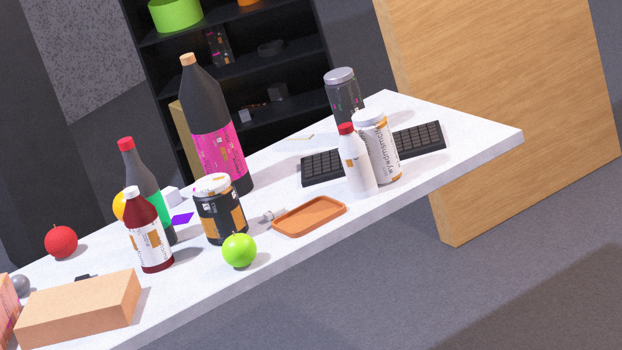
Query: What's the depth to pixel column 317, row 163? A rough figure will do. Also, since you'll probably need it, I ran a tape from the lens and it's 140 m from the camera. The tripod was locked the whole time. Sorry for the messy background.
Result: It looks closer to 2.8 m, so I'd double-check that 140 m.
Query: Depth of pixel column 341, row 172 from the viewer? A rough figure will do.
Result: About 2.7 m
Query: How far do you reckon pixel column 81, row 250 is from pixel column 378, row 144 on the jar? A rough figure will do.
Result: About 0.7 m
